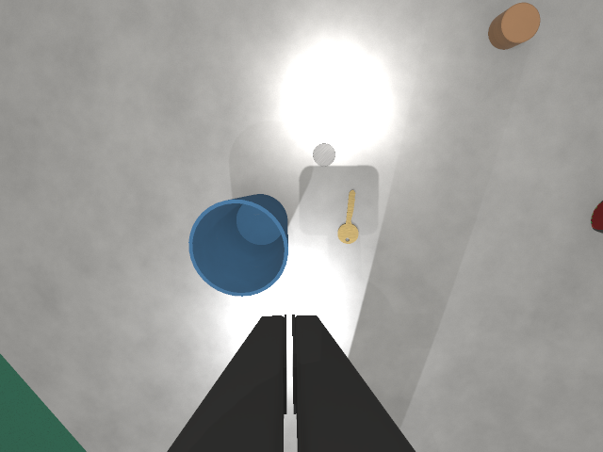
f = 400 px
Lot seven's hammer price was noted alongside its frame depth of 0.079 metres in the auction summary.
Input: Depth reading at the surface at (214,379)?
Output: 0.458 metres
